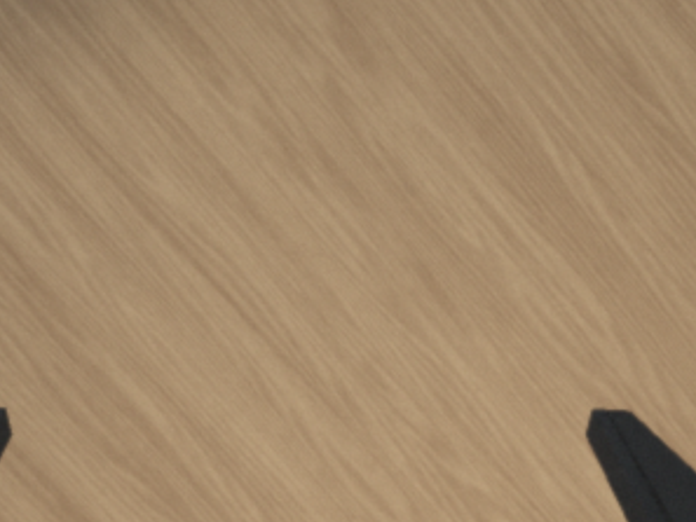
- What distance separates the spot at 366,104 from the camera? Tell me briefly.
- Its depth is about 31.5 cm.
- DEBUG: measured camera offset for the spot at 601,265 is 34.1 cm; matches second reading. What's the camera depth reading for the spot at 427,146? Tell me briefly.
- Depth: 32.5 cm.
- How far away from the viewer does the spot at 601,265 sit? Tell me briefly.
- 34.1 cm, going by the figure you gave.
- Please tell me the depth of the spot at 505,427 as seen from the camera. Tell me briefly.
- 34.4 cm.
